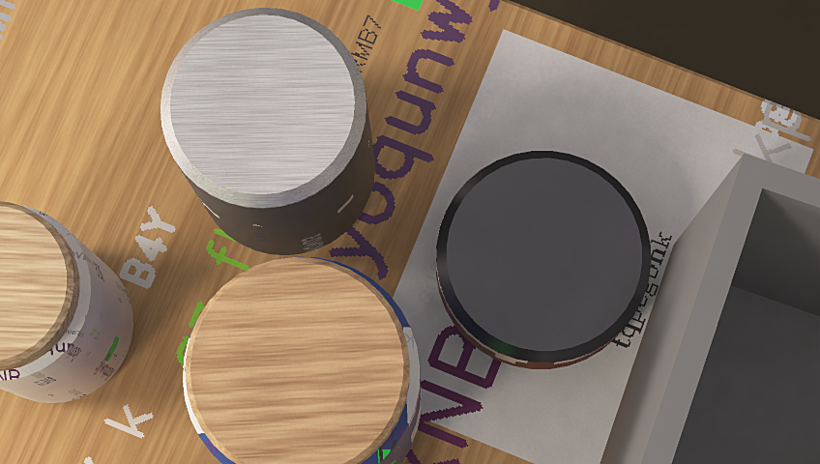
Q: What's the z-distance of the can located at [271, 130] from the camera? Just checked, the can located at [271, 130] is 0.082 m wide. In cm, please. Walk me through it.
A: Physical span ≈ 8.2 cm (from the question)
Endpoints: (190, 184), (360, 74)
Apparent span = √((360 − 190)² + (184 − 74)²) = 202 px
Focal length ≈ 1800 px
Depth = focal length × physical span ÷ apparent span = 1800 × 8.2 ÷ 202 = 73.1 cm
